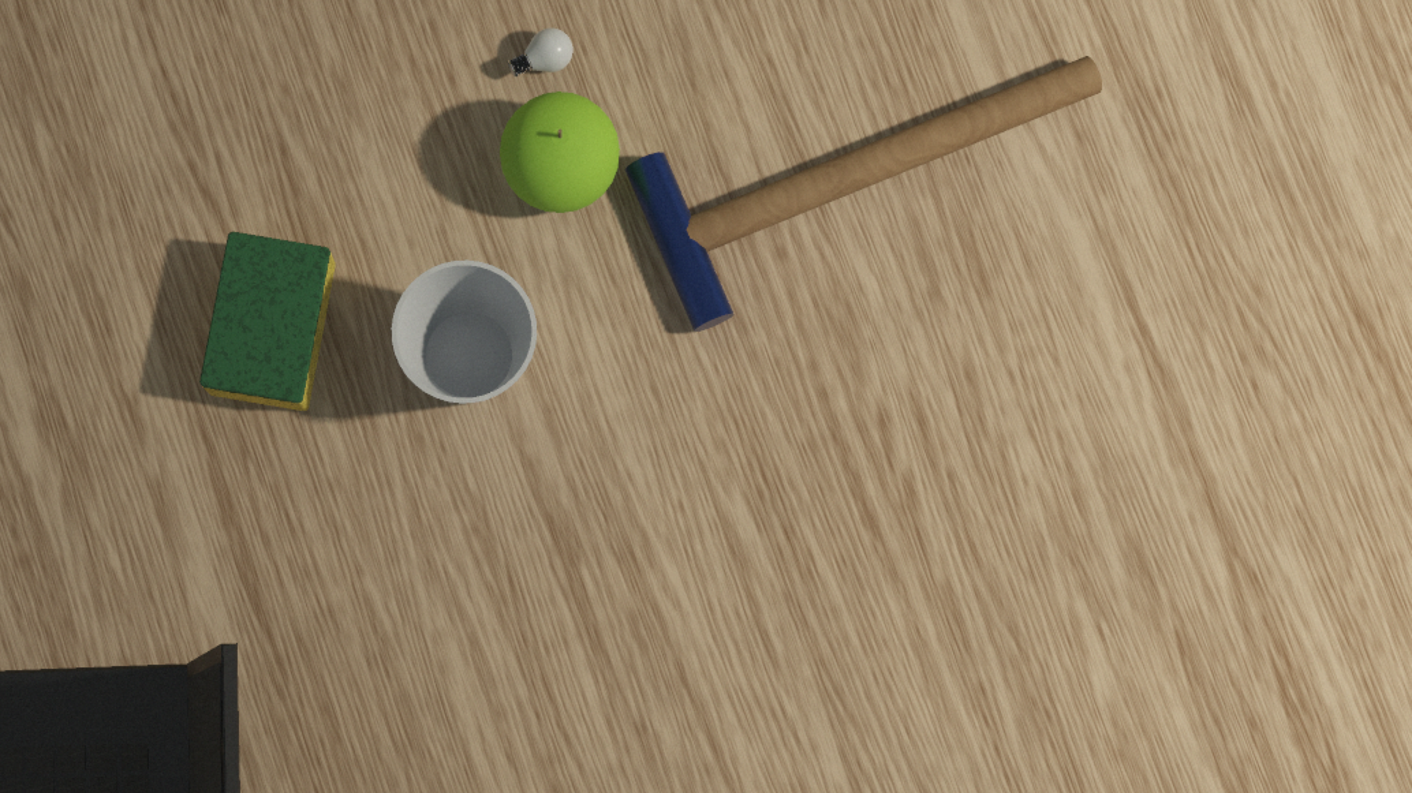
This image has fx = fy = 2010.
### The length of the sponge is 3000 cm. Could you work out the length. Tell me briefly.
3000 cm can't be right. It looks like about 10 cm.

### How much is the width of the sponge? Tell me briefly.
Around 7 cm, I'd say.

